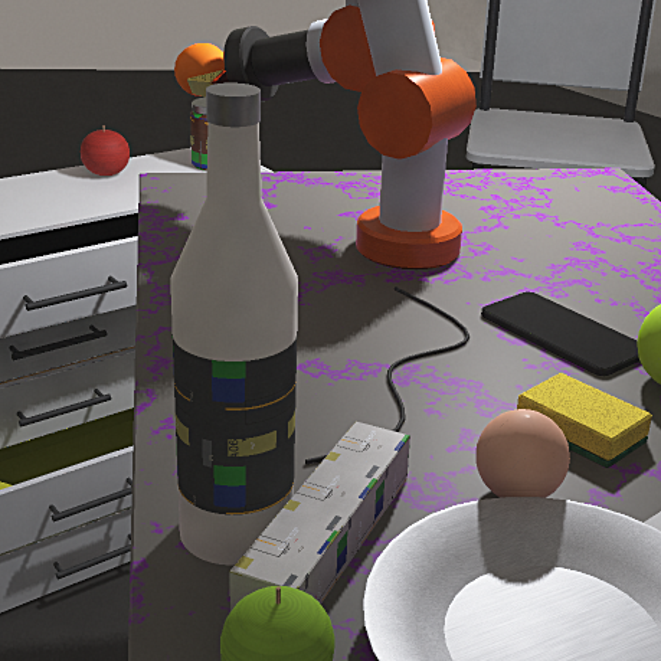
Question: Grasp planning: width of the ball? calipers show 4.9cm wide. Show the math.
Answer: True size = 4.9 cm, as given
No estimate is needed, so the answer is 4.9 cm.
